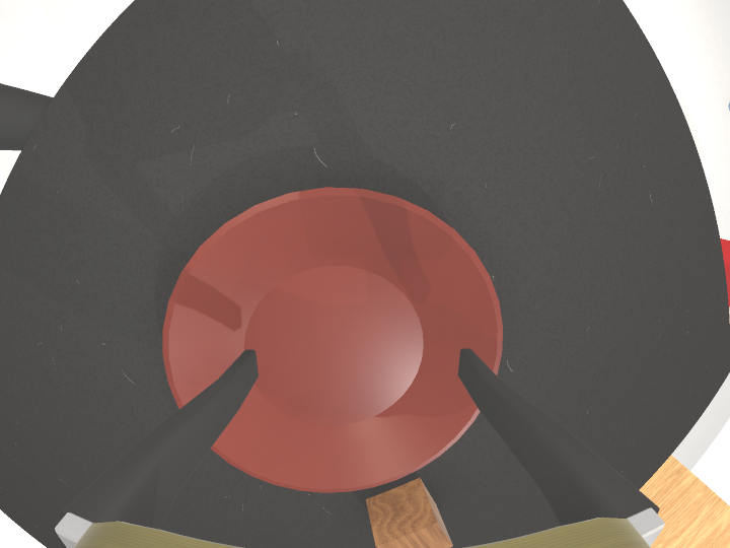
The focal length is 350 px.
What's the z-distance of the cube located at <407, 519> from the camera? approximately 17.4 cm
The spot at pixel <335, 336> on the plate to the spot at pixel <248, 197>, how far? approximately 7.6 cm
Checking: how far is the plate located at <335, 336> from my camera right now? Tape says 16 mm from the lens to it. 16 mm can't be right. It looks like about 16.3 cm.
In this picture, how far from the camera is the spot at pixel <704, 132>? approximately 112.8 cm
